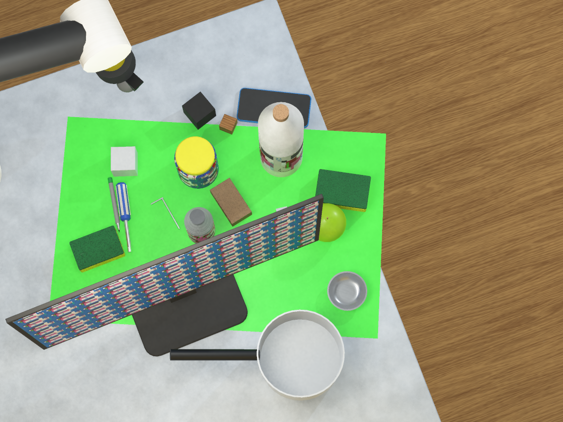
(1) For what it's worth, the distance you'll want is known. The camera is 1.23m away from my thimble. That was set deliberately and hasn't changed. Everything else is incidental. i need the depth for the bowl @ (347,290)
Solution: Approximately 2.7m.
